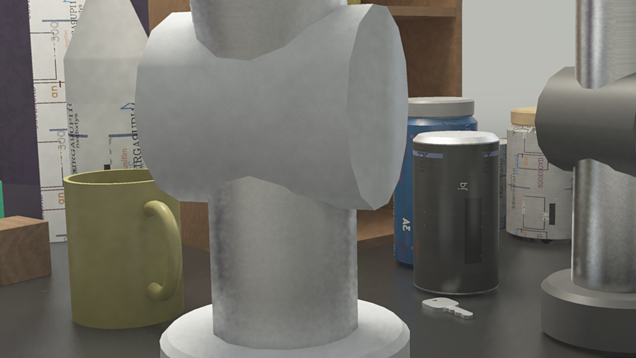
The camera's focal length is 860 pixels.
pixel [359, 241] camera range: 32.4 inches.
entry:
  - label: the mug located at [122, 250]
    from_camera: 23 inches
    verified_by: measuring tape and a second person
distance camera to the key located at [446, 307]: 24.2 inches.
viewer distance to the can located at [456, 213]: 25 inches.
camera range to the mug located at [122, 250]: 23 inches.
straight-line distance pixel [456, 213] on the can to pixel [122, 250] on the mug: 9.5 inches.
